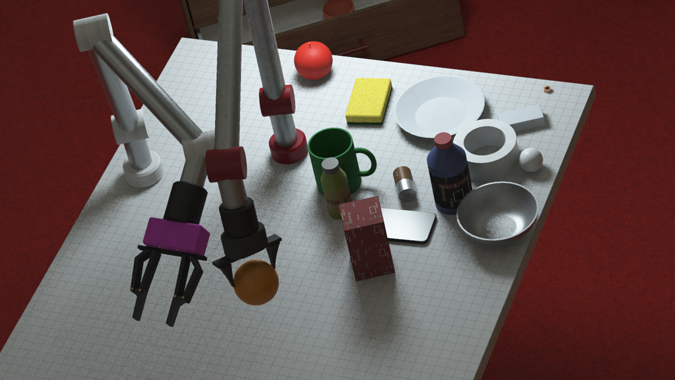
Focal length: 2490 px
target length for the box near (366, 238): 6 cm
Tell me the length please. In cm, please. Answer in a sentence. The true length of the box near (366, 238), not its pixel size, is 14 cm.
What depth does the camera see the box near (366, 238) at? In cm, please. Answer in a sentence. Measured from the camera, the box near (366, 238) is 425 cm away.
